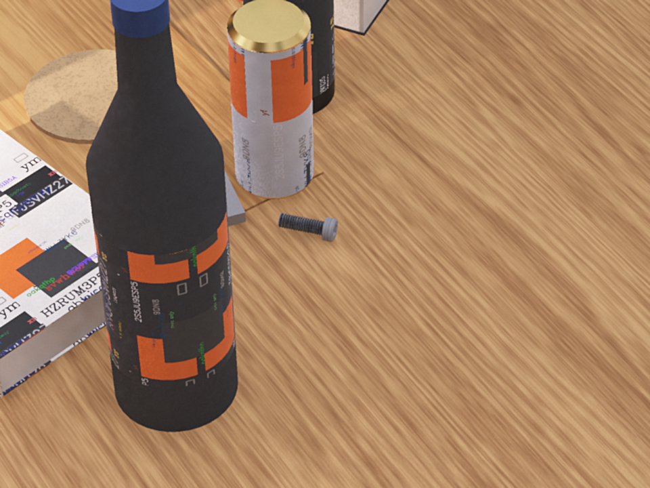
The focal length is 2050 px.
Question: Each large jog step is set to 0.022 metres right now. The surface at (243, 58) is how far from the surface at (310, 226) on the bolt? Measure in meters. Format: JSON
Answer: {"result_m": 0.125}

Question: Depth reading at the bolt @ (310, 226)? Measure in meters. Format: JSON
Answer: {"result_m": 1.342}

